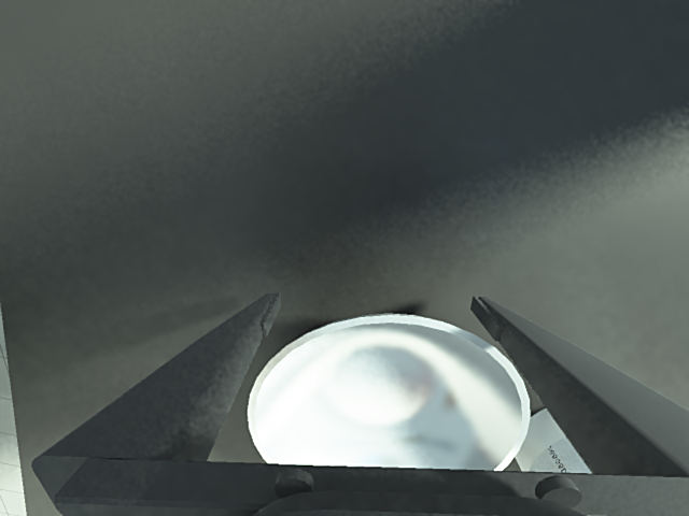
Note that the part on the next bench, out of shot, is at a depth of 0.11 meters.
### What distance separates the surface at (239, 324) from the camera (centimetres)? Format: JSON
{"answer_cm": 8.3}

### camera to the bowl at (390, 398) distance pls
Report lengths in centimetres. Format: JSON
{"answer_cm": 13.6}

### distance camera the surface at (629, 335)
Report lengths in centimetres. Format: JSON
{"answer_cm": 12.2}

